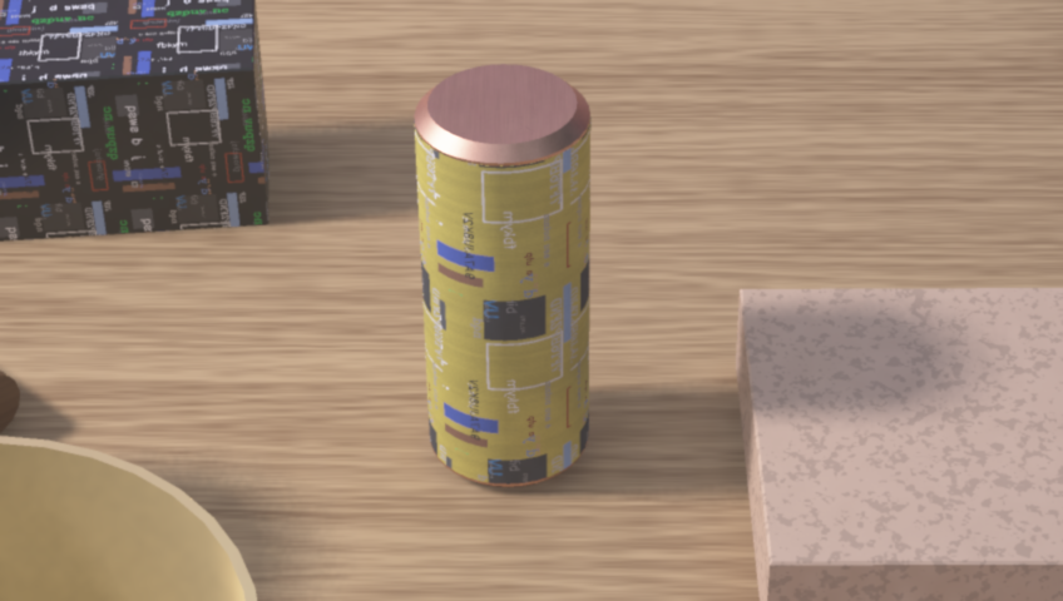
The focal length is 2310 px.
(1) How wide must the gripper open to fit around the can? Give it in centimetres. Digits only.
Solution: 5.2
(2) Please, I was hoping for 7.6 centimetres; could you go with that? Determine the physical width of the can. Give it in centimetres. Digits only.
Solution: 5.2
